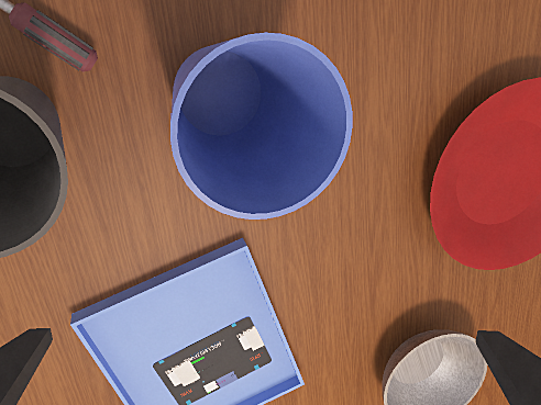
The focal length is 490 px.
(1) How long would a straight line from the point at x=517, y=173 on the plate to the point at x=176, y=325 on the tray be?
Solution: 306 mm.
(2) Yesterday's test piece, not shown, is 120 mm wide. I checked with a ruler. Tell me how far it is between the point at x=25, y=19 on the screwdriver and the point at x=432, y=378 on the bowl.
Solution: 449 mm.
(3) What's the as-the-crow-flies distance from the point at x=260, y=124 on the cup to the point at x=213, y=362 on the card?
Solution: 202 mm.
